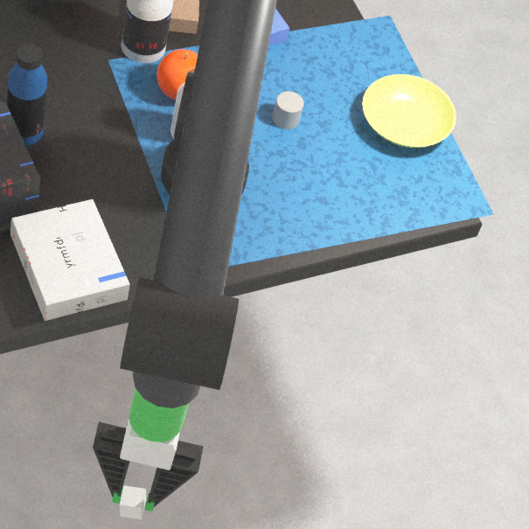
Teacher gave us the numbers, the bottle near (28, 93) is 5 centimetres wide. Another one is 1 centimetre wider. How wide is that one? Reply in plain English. It works out to 6 centimetres.
